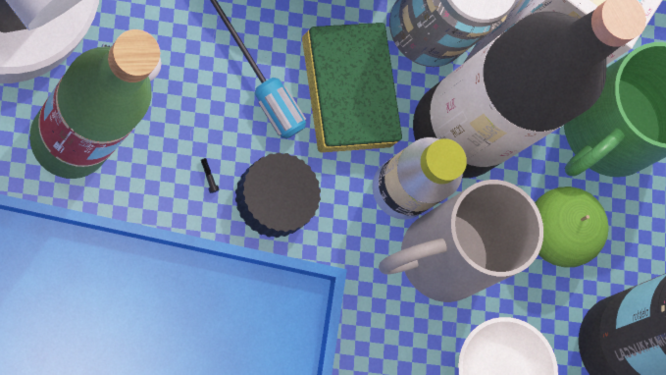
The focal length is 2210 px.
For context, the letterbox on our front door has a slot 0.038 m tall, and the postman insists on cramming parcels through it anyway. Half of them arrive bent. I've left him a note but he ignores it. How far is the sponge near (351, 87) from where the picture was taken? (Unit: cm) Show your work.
Real size ≈ 9.5 cm
Edge pixels: (343, 24), (360, 149)
Apparent size = √((360 − 343)² + (149 − 24)²) = 126 px
Distance from the camera = focal length × real size / apparent size = 2210 × 9.5 / 126 = 166.6 cm
